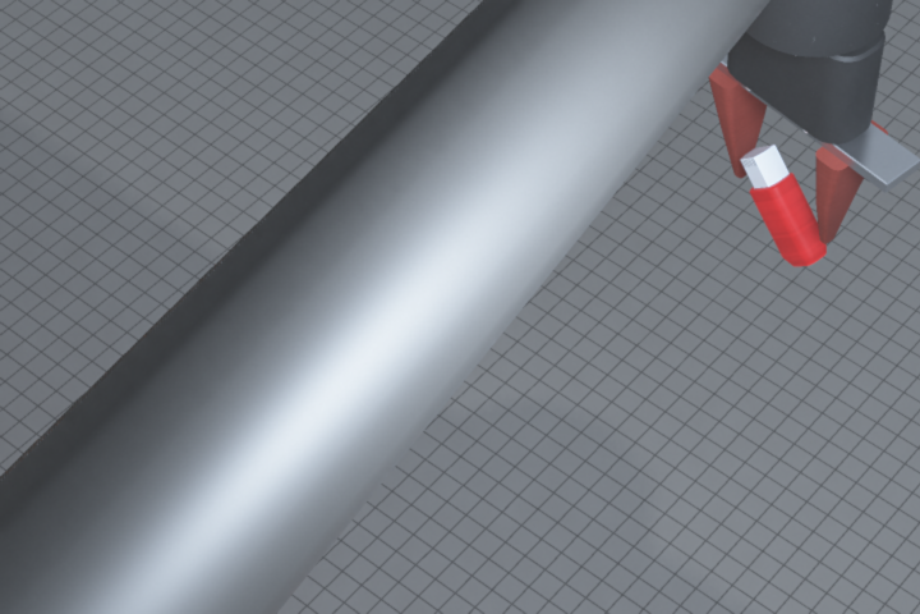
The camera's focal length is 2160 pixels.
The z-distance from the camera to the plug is 38.2 inches.
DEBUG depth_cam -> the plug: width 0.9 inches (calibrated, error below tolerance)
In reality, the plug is 0.9 inches wide.
